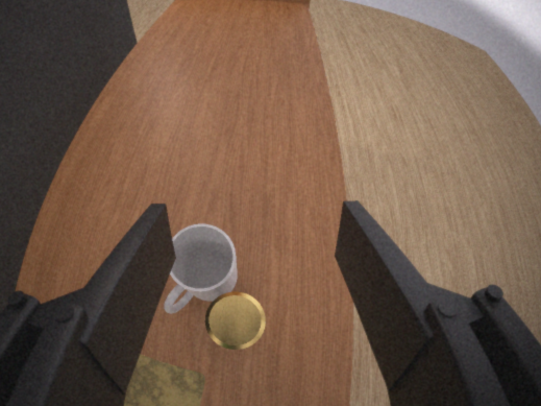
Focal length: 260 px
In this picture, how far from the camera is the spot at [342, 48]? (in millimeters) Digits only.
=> 2283
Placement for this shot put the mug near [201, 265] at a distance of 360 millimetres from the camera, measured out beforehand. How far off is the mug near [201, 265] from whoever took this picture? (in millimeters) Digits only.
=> 360
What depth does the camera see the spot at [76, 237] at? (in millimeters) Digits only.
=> 354
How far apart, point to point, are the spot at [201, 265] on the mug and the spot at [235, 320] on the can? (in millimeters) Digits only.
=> 163
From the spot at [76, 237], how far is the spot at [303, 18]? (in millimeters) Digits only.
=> 957
